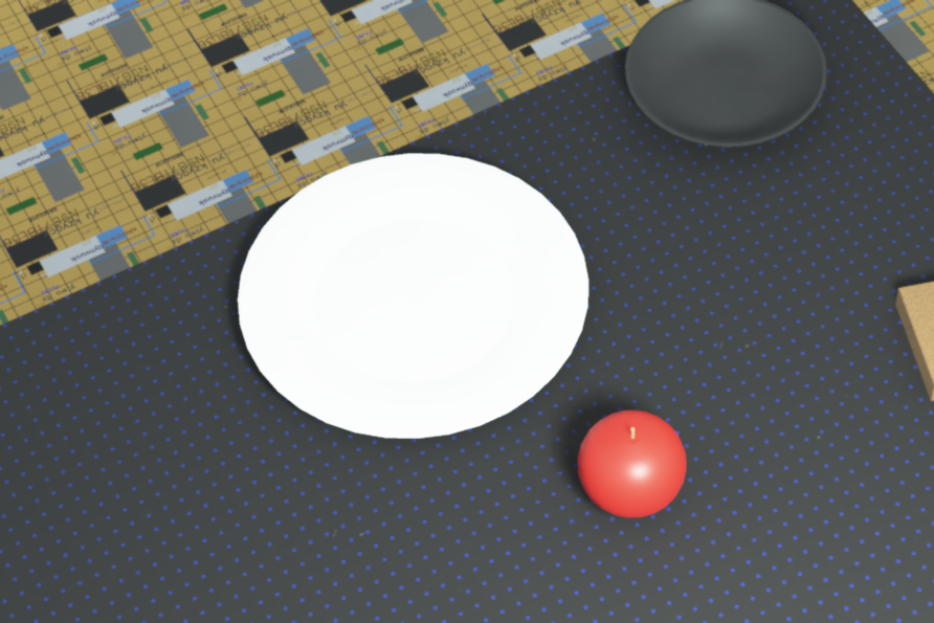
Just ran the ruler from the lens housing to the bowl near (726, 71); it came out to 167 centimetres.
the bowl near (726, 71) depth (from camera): 167 centimetres
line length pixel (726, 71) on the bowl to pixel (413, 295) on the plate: 29 centimetres
